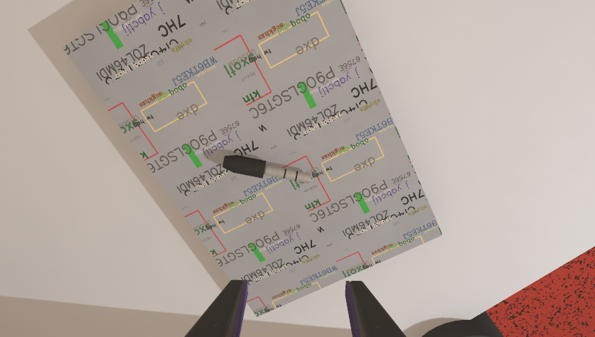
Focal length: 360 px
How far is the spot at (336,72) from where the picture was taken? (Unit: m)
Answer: 0.211 m
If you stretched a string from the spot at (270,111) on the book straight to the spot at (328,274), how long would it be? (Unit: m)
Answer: 0.127 m
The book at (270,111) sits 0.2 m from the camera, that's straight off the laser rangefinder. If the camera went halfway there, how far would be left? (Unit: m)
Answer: 0.1 m
